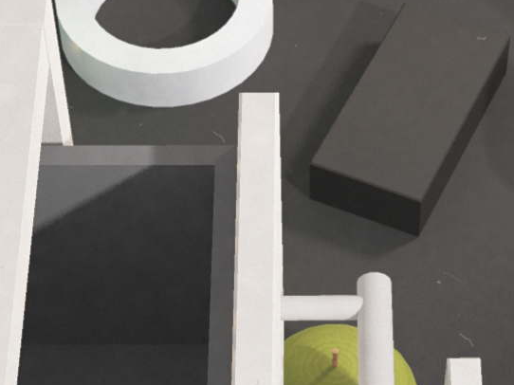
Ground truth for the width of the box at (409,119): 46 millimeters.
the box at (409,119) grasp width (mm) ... 46
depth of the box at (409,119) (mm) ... 715
